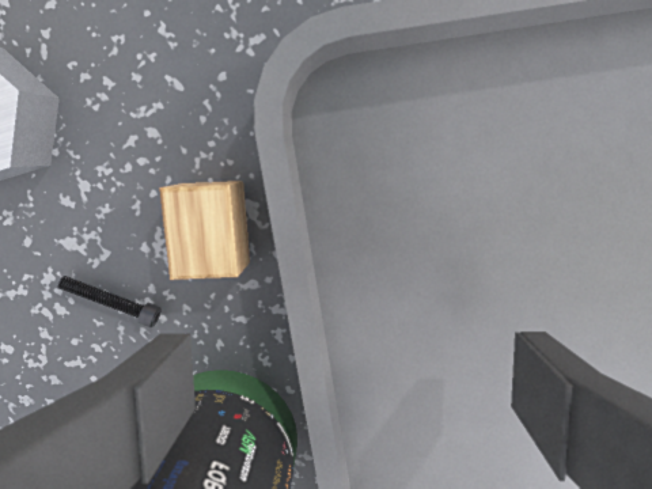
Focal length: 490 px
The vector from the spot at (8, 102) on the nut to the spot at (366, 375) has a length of 5.5 in.
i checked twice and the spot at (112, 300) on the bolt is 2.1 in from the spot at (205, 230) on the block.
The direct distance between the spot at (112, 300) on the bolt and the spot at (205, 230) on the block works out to 2.1 in.
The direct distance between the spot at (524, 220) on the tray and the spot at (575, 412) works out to 3.2 in.
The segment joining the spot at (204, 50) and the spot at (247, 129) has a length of 1.2 in.
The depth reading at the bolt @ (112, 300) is 7.2 in.
